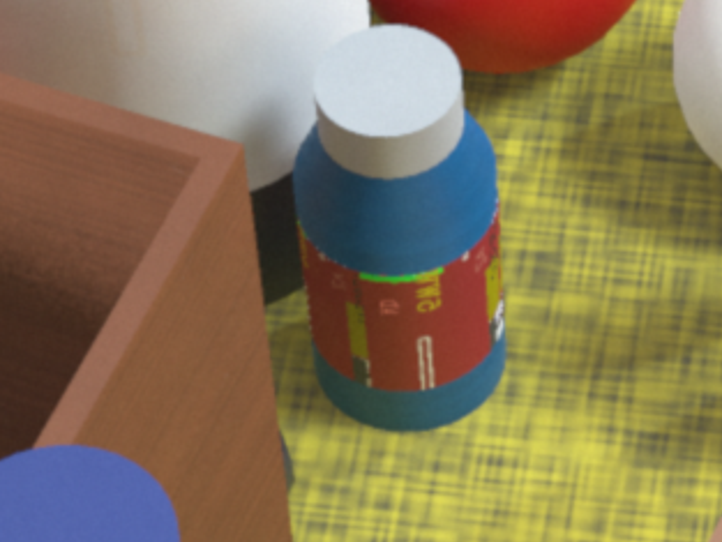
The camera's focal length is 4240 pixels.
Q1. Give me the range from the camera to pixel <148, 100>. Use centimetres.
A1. 88 centimetres

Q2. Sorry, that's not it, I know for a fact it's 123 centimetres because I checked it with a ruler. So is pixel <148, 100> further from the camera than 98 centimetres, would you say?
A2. yes

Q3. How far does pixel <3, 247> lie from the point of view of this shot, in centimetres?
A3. 111 centimetres

